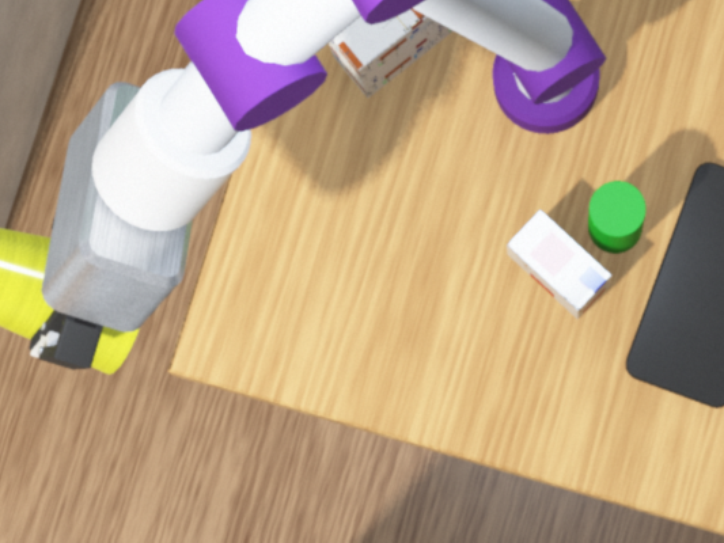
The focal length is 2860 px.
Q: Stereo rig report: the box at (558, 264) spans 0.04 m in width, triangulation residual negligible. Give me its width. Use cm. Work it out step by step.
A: True size = 4.0 cm (your figure)
Answer: 4.0 cm
